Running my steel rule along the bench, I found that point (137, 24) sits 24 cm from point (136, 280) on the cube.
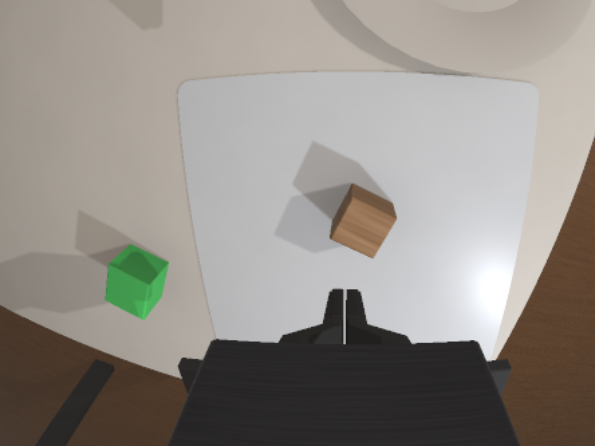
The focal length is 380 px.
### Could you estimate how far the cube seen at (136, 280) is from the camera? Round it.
34 cm.

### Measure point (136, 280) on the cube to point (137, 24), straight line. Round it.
I get 24 cm.

